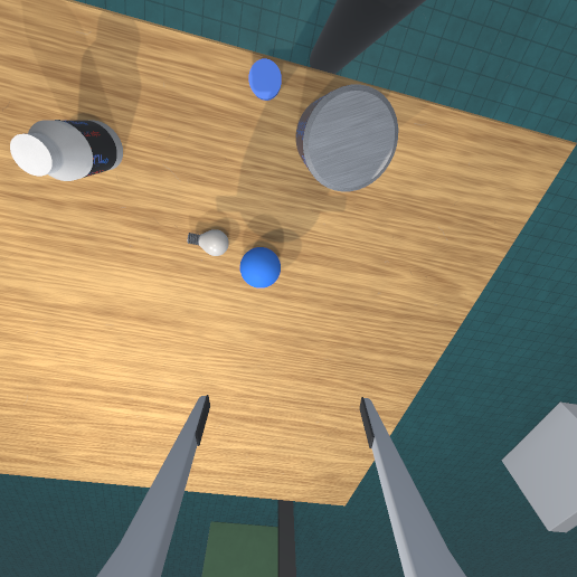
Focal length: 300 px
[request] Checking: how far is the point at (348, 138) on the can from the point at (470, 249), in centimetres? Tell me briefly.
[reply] 26.5 centimeters or so.
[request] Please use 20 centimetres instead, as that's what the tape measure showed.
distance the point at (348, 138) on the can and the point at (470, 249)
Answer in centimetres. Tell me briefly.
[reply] 20 centimeters
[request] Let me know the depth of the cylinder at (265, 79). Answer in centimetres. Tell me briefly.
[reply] 21.3 centimeters from the camera.
